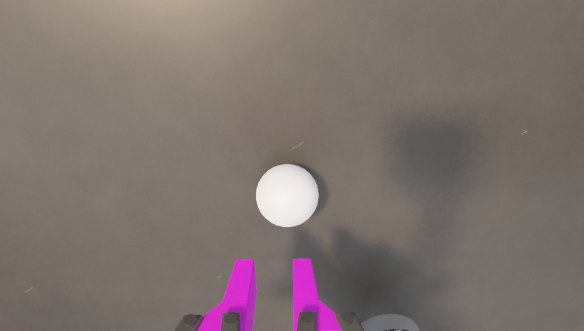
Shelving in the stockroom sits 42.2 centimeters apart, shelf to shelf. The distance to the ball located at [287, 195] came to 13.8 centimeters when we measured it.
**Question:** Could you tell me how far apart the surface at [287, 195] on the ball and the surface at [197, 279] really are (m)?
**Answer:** 0.096

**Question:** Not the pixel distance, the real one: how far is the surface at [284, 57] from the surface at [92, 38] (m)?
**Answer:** 0.081

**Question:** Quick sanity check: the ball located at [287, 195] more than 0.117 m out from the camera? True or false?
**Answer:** true

